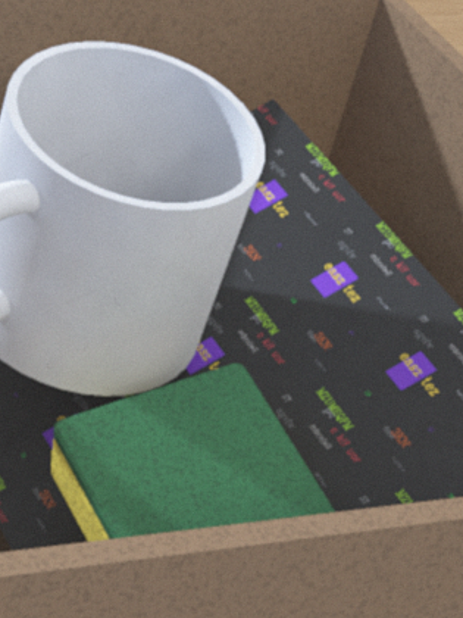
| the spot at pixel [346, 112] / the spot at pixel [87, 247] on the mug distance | 24.1 cm. |
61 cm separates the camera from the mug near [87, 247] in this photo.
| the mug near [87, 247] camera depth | 61 cm. |
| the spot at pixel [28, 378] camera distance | 69.1 cm. |
